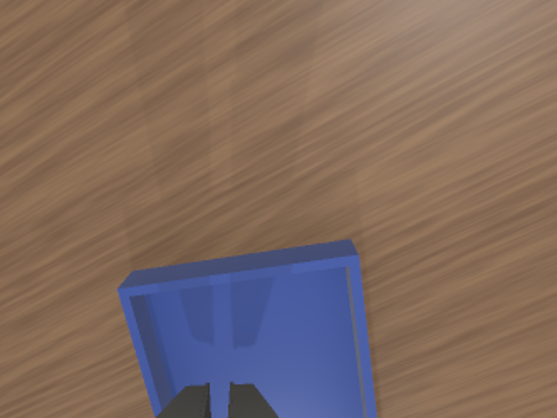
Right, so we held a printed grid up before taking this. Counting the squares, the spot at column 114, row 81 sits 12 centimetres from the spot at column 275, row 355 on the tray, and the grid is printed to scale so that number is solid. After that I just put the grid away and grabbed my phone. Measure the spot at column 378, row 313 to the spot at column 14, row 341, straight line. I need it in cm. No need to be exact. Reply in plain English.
Straight-line distance, the spot at column 378, row 313 to the spot at column 14, row 341: 15 centimetres.

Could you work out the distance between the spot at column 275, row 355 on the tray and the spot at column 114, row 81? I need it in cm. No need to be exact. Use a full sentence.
Going straight from the spot at column 275, row 355 on the tray to the spot at column 114, row 81 covers 12 centimetres.

